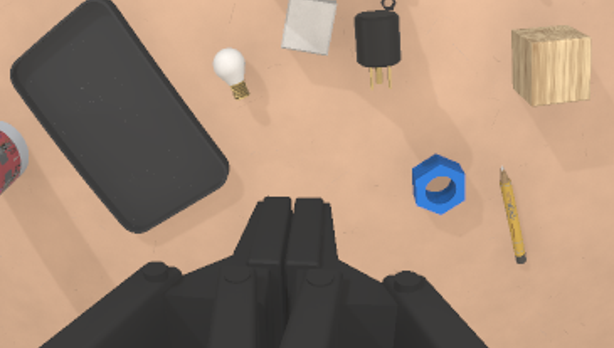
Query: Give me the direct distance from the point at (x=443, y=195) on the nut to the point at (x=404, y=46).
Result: 4.9 inches
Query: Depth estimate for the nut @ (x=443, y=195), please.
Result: 16.9 inches
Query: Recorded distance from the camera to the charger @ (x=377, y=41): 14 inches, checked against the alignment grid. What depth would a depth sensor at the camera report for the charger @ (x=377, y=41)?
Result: 14 inches
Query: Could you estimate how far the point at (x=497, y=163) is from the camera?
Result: 16.8 inches
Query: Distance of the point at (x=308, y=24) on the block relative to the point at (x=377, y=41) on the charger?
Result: 1.9 inches
